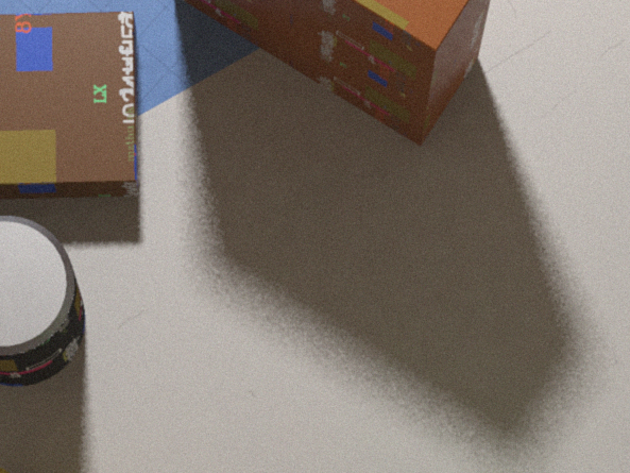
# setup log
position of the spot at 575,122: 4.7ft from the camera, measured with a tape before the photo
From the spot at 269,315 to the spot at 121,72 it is 0.4ft.
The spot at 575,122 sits 4.7ft from the camera.
